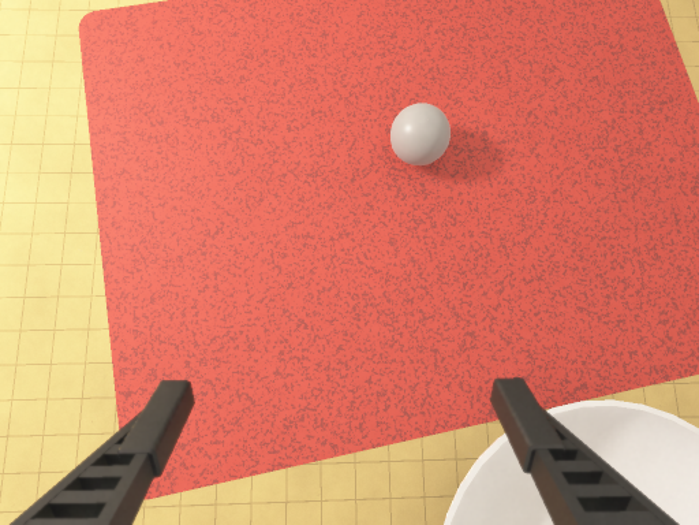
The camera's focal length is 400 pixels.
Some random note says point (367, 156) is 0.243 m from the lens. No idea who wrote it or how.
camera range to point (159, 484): 0.244 m
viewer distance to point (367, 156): 0.285 m
